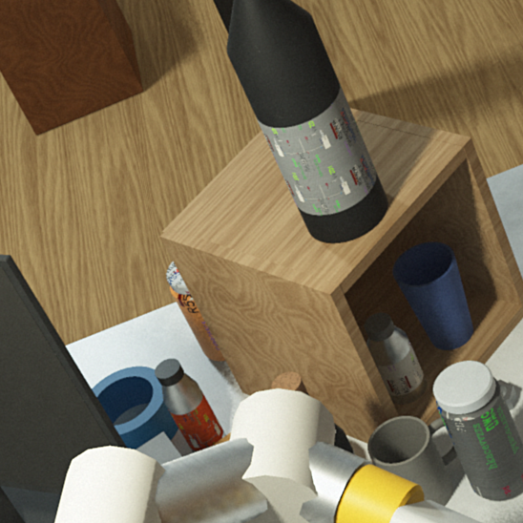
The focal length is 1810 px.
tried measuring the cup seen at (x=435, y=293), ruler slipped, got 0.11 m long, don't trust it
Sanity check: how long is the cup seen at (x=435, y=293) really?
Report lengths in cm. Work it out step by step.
Distance ≈ 198.9 cm
Edge pixels: (415, 247), (463, 344)
Apparent span = √((463 − 415)² + (344 − 247)²) = 108 px
Real span = distance × apparent span / focal length = 198.9 × 108 / 1810 = 11.9 cm
